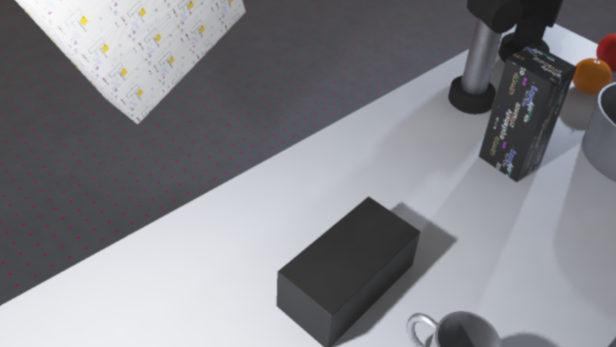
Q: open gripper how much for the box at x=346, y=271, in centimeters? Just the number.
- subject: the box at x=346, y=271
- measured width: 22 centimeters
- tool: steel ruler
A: 22
